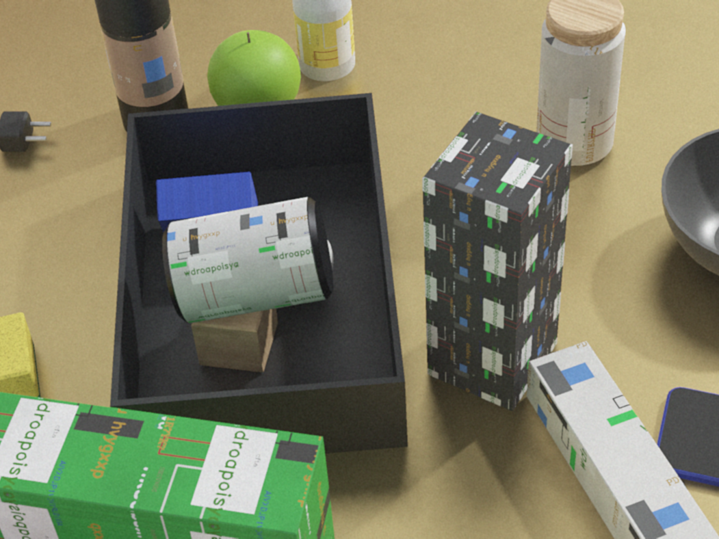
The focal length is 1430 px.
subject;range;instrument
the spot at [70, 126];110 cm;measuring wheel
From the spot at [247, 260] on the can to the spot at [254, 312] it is 5.7 cm.
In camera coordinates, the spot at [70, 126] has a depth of 110 cm.
